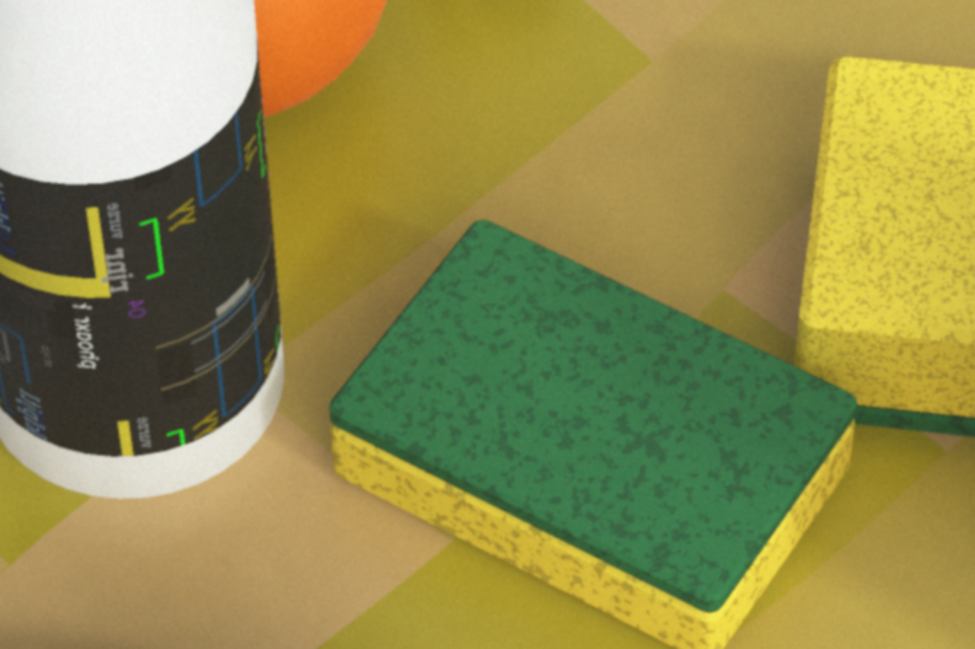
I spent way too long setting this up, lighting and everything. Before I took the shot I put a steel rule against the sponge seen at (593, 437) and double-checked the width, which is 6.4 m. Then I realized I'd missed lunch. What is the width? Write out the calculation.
6.4 m can't be right, so I'll go by the picture.
Distance from the camera ~ 78.1 cm
Endpoints: (520, 569), (657, 301)
Apparent size = sqrt((657 - 520)**2 + (569 - 301)**2) = 301 px
Focal length ~ 3790 px
Real size = distance from the camera * apparent size / focal length = 78.1 * 301 / 3790 = 6.2 cm
